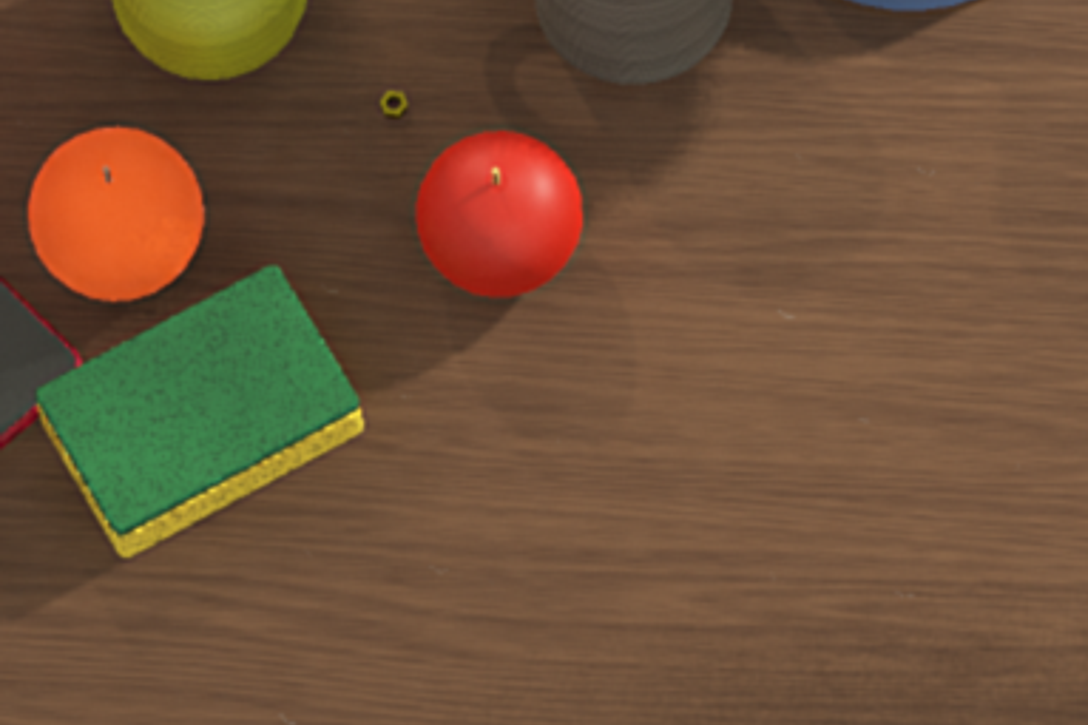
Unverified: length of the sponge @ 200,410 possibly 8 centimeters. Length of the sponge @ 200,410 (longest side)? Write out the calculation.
Depth ≈ 231.6 cm
Endpoints: (75, 477), (322, 343)
Size in pixels = √((322 - 75)² + (477 - 343)²) = 281 px
Focal length ≈ 6090 px
True size = depth · size in pixels / focal length = 231.6 · 281 / 6090 = 10.7 cm
